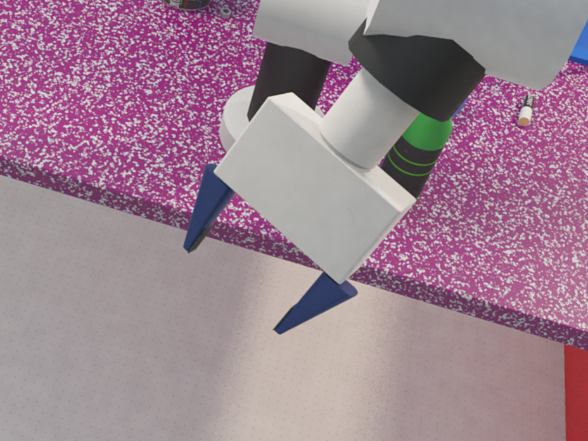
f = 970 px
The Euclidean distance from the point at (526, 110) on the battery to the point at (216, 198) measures 747 mm.
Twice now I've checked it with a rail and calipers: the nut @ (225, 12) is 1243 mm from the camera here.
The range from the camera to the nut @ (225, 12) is 1243 mm.
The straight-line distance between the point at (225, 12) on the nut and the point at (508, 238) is 460 mm.
